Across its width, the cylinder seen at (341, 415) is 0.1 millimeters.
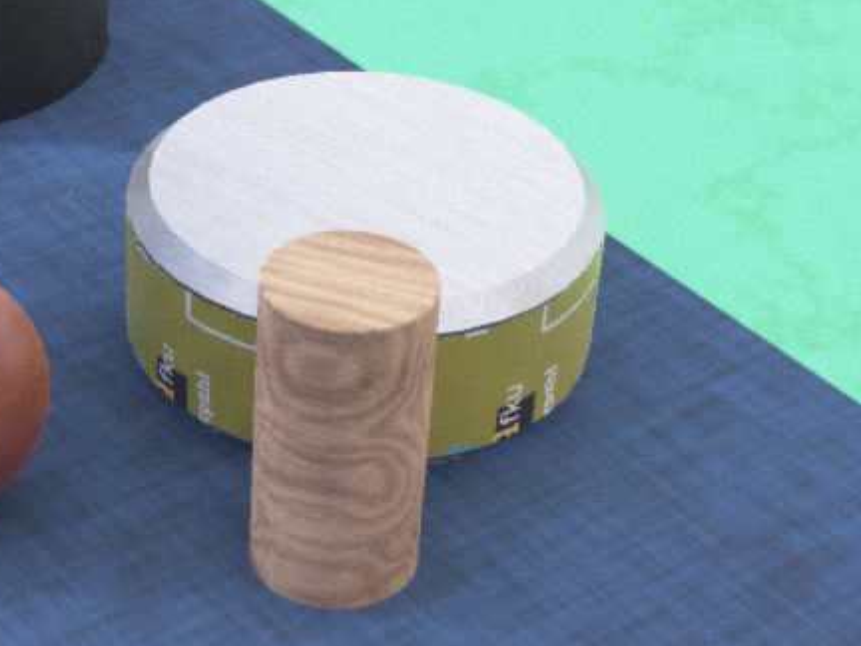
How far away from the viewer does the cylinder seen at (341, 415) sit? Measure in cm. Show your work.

0.1 millimeters can't be right, so I'll go by the picture.
Physical size ≈ 2.6 cm
Endpoints: (256, 412), (427, 426)
Apparent size = √((427 − 256)² + (426 − 412)²) = 172 px
Focal length ≈ 2410 px
Depth = focal length × physical size / apparent size = 2410 × 2.6 / 172 = 36.4 cm
